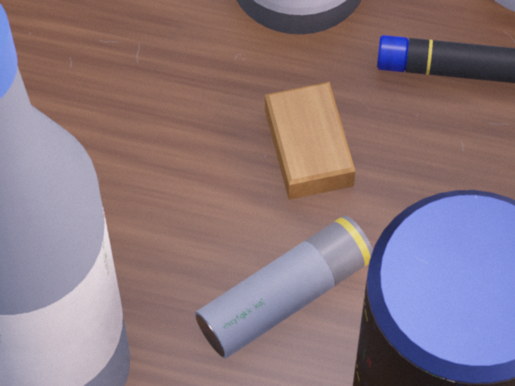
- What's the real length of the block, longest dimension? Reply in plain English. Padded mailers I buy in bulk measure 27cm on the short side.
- Looks like 4.4cm.
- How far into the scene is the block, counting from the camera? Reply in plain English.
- That's 66.5cm.
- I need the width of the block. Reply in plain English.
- Approximately 2.8cm.
